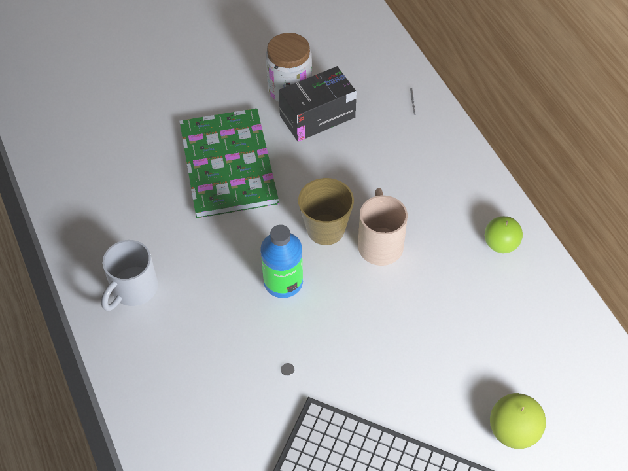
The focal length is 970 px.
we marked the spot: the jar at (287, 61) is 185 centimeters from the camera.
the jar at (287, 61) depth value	185 centimeters.
